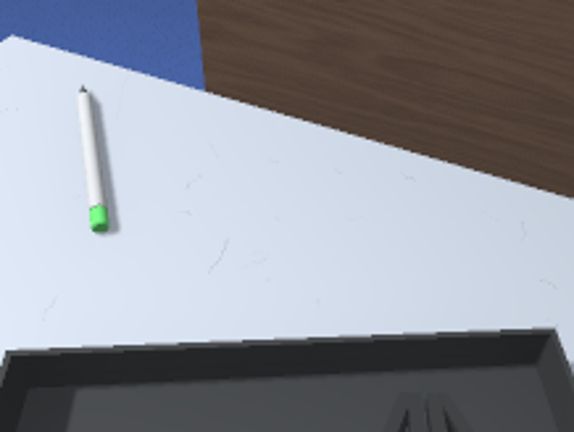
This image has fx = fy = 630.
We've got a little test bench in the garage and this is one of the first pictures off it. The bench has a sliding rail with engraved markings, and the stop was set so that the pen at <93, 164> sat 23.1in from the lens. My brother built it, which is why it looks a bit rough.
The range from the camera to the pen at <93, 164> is 23.1in.
